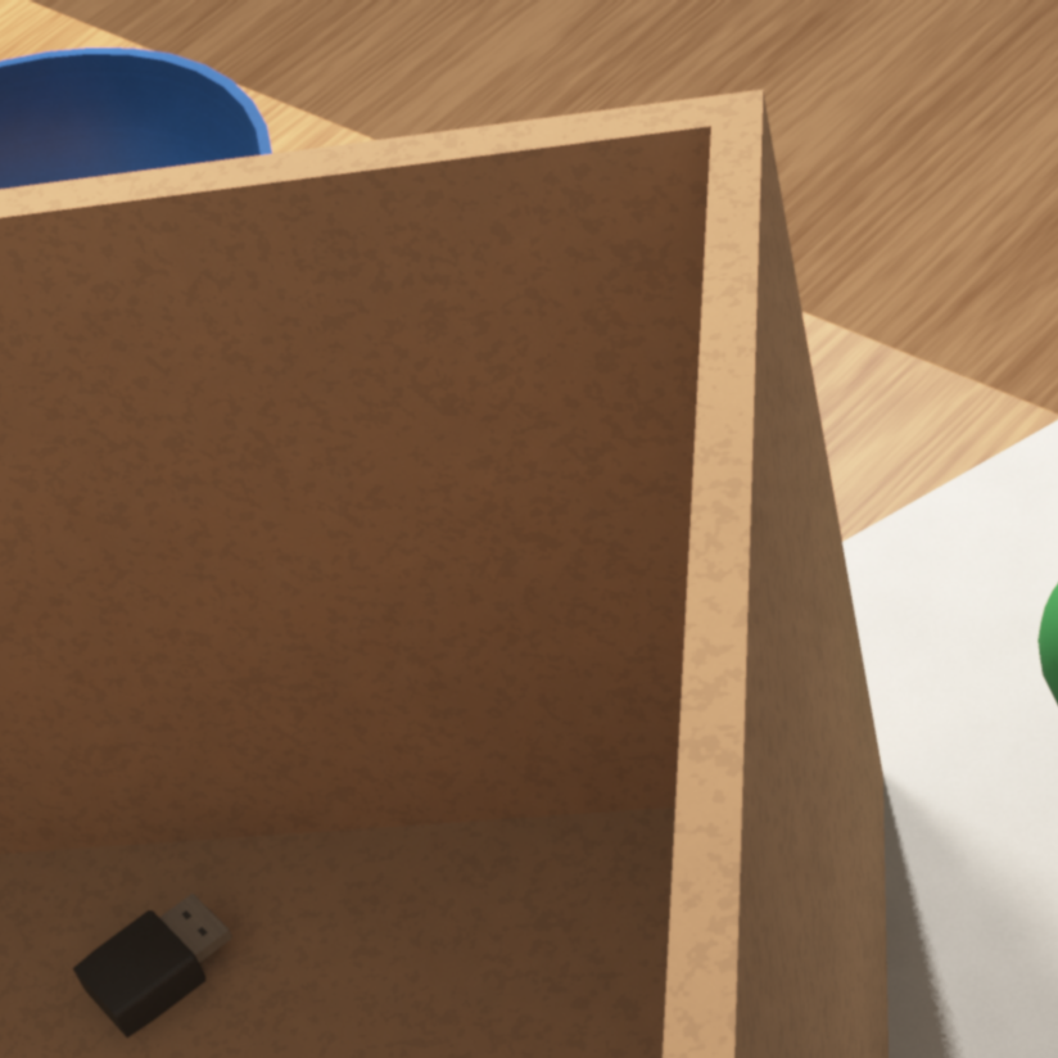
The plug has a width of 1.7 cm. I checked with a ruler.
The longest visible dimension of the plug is 2.6 cm.
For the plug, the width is 1.7 cm.
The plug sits 46.1 cm from the camera.
